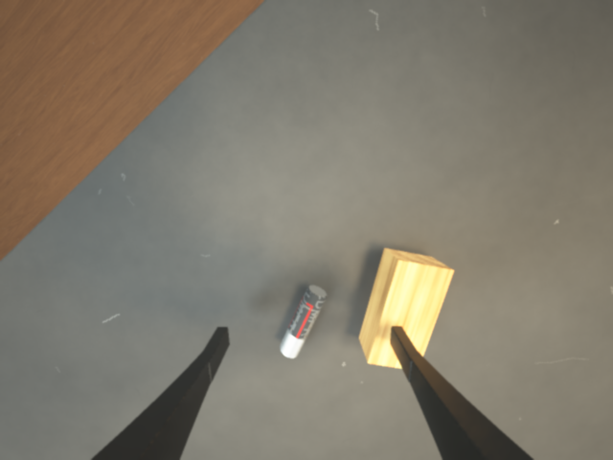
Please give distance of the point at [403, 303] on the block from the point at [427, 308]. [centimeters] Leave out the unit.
1.5
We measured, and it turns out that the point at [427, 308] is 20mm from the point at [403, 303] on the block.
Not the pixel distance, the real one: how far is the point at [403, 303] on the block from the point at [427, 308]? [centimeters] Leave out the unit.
2
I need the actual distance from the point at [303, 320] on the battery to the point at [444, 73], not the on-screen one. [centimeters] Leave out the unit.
22.3
